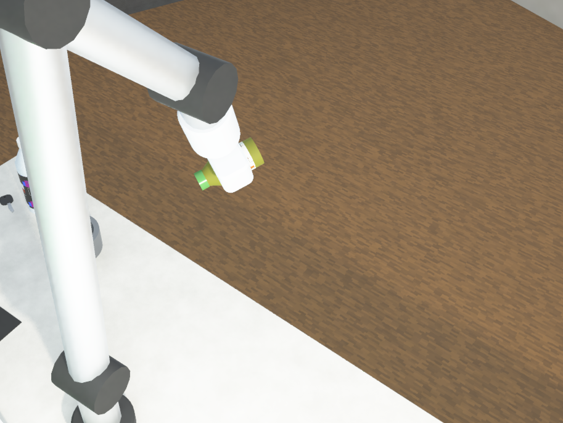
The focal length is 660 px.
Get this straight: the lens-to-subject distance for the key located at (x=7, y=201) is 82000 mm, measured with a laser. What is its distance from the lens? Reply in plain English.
82000 mm can't be right. It looks like about 1367 mm.
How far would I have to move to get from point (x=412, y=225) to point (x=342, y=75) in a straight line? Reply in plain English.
About 1044 mm apart.
